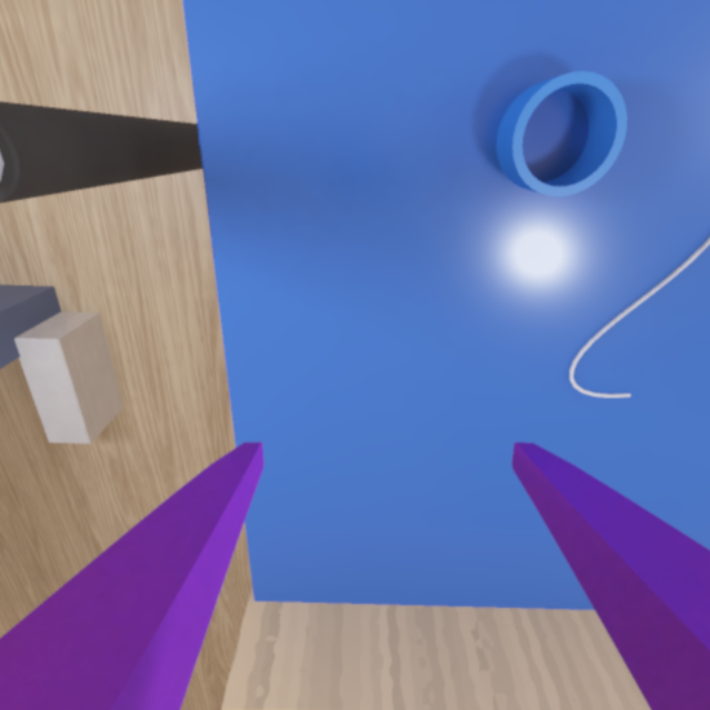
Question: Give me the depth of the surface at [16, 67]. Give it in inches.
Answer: 40.7 in

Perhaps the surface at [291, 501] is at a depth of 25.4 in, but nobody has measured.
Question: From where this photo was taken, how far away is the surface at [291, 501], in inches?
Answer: 23.7 in

